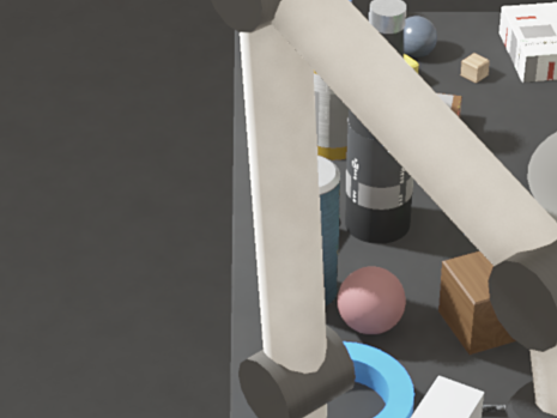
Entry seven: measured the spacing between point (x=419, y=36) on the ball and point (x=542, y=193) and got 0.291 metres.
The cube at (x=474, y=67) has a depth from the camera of 1.896 metres.
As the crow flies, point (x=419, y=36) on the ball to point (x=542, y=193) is 0.291 metres.
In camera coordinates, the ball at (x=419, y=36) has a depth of 1.916 metres.
